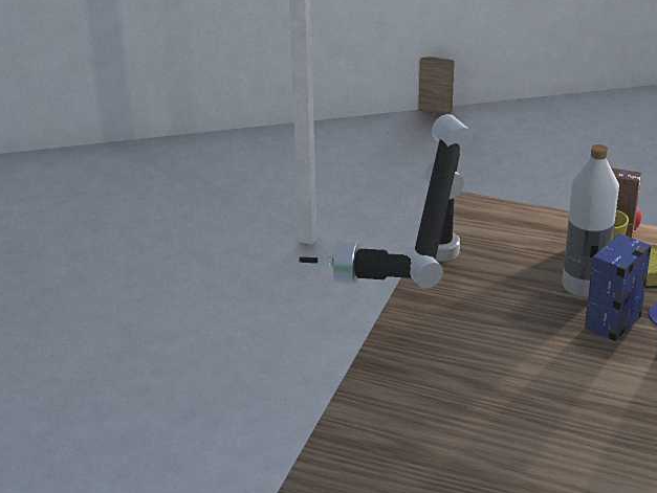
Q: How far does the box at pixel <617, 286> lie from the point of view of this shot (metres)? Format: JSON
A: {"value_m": 2.36}
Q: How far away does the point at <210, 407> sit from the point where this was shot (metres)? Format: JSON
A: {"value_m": 3.7}
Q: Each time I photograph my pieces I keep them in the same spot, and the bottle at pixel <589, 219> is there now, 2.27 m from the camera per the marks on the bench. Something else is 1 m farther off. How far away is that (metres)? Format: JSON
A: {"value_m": 3.27}
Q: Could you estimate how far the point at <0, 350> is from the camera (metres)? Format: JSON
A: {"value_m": 3.66}
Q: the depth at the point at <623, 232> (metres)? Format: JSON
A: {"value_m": 2.38}
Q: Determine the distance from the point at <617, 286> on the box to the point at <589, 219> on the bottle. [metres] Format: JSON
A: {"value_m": 0.14}
